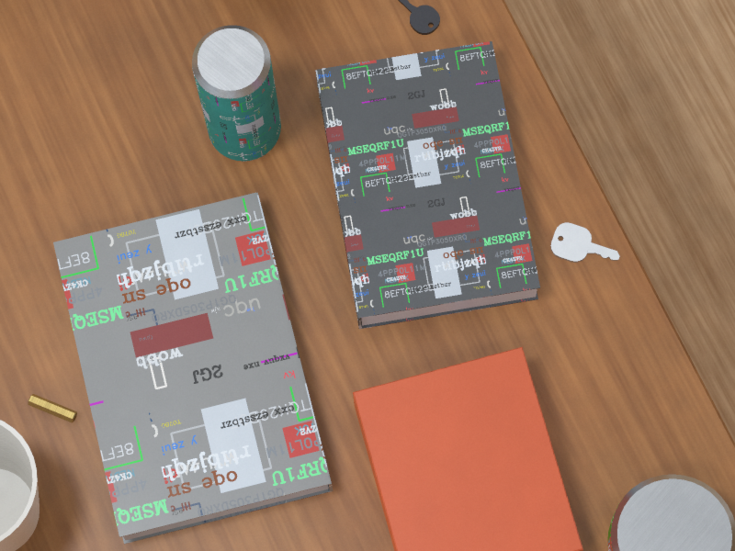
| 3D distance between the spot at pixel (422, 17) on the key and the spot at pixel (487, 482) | 0.36m. |
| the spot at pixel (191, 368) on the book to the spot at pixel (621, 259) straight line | 0.31m. |
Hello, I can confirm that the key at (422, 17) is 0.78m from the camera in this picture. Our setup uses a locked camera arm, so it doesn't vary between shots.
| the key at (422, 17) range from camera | 0.78m. |
